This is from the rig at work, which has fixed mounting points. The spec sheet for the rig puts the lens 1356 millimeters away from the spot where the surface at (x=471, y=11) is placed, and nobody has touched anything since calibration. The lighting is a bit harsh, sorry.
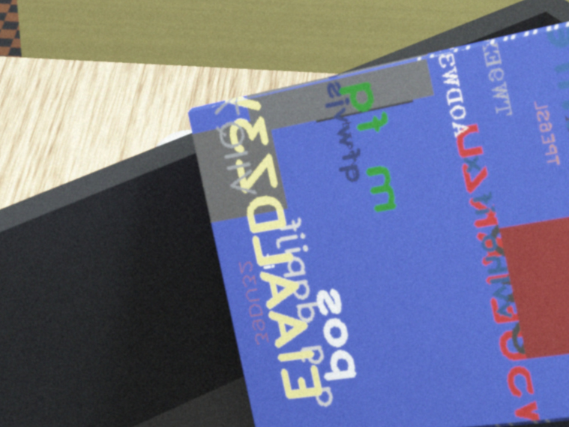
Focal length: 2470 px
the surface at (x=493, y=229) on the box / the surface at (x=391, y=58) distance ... 138 millimeters
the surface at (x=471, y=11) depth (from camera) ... 1356 millimeters
